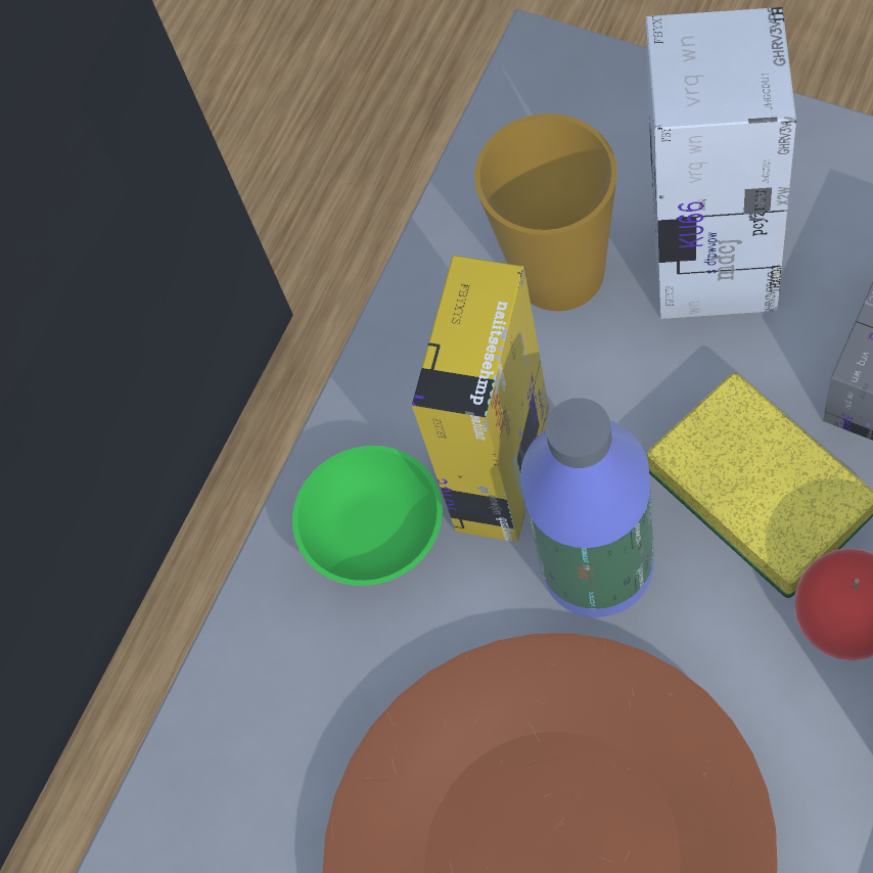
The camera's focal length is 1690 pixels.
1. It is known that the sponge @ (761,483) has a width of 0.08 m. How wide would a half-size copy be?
0.04 m
